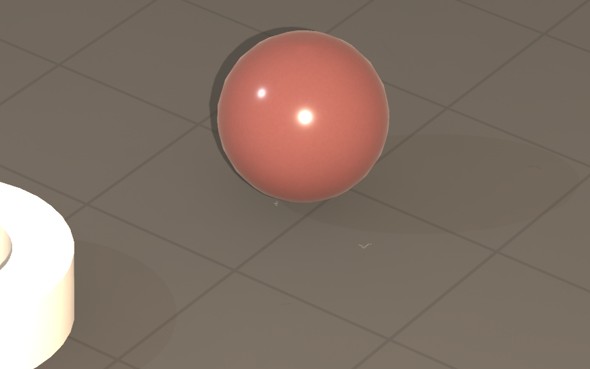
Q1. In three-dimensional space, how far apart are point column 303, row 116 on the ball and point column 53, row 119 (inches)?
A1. 3.4

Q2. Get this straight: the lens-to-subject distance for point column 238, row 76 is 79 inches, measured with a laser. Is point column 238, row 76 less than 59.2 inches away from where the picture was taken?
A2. nope

